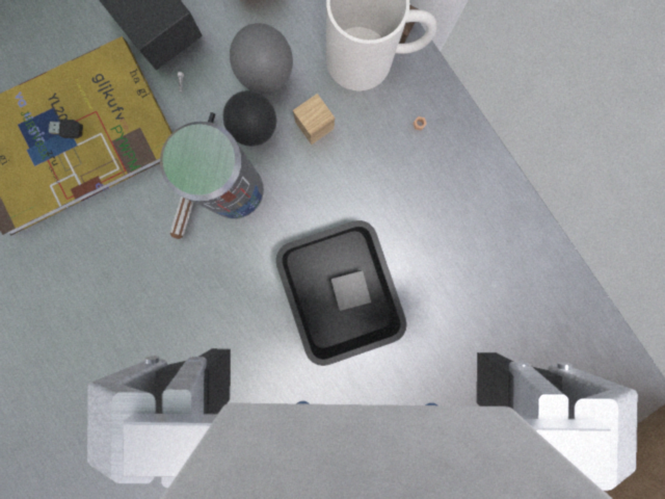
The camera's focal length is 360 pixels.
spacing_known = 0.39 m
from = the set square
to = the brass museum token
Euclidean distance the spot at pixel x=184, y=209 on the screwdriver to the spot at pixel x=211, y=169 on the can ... 0.13 m
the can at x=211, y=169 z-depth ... 0.29 m
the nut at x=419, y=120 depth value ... 0.42 m
